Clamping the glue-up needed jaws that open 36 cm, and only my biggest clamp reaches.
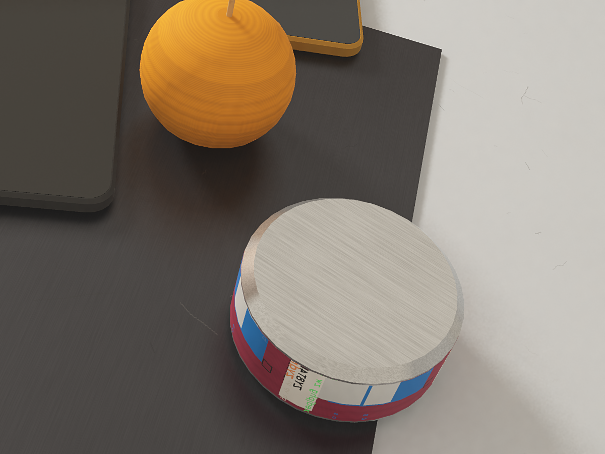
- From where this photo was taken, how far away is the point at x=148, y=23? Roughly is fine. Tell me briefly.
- The z-distance from the camera to the point at x=148, y=23 is 50 cm.
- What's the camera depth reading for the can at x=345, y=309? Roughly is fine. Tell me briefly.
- The z-distance from the camera to the can at x=345, y=309 is 37 cm.
